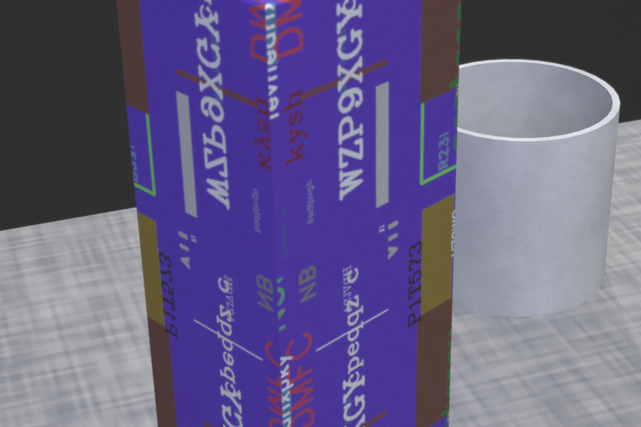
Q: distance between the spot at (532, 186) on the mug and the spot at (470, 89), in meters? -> 0.082 m
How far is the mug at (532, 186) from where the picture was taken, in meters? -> 0.569 m
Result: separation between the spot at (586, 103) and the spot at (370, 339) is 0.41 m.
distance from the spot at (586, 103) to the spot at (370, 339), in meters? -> 0.41 m
